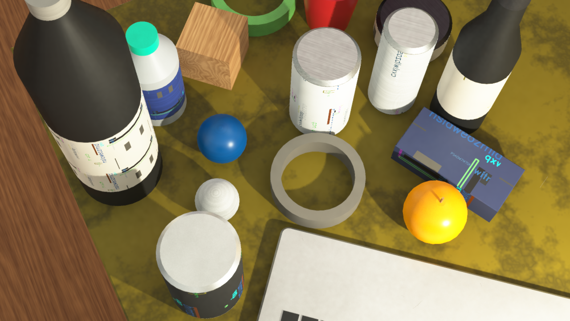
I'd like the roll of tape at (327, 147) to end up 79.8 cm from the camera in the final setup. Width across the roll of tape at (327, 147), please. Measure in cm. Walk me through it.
Depth ≈ 79.4 cm
Opposite edges: (270, 180), (365, 180)
Apparent span = 365 - 270 = 95 px
Focal length ≈ 780 px
Physical span = depth * apparent span / focal length = 79.4 * 95 / 780 = 9.7 cm
